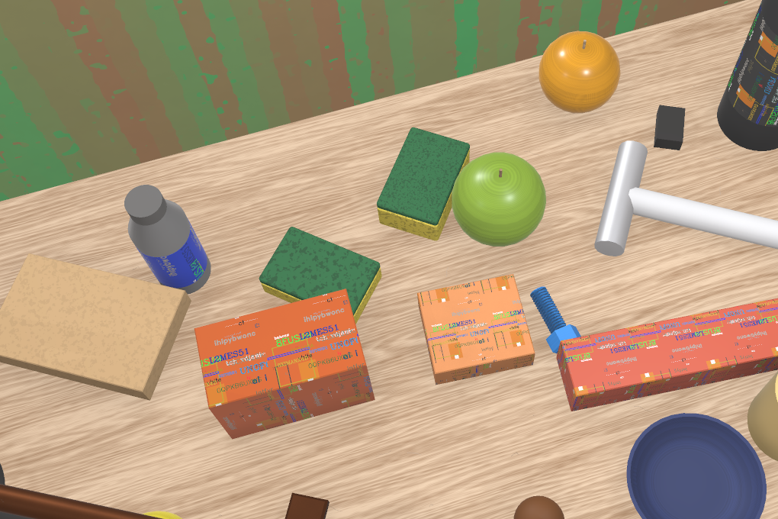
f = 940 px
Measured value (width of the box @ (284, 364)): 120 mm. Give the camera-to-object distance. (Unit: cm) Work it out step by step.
Real size = 12.0 cm, as given
Opposite edges: (204, 386), (360, 345)
Size in the image = sqrt((360 - 204)**2 + (386 - 345)**2) = 161 px
Depth = focal length * real size / size in the image = 940 * 12.0 / 161 = 70.1 cm
